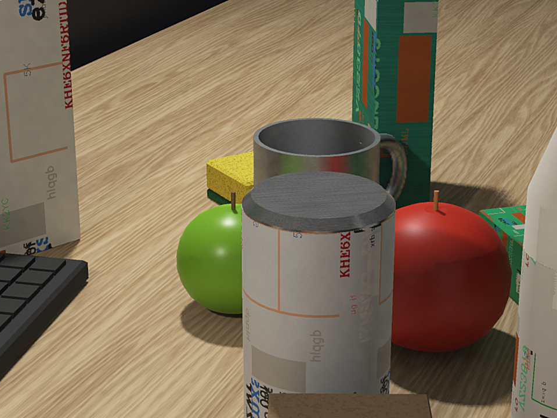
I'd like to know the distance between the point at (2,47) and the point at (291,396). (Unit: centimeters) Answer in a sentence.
In the real scene, the point at (2,47) and the point at (291,396) are separated by 32.1cm, point to point.
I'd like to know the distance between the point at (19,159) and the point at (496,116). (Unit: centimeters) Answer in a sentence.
A straight line from the point at (19,159) to the point at (496,116) would be 45.4cm long.
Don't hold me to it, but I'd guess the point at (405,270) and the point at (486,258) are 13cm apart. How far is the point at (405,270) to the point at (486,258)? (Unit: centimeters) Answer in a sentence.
The vector from the point at (405,270) to the point at (486,258) has a length of 4.2cm.
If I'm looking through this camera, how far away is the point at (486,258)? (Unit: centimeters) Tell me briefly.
The point at (486,258) sits 63.9cm from the camera.
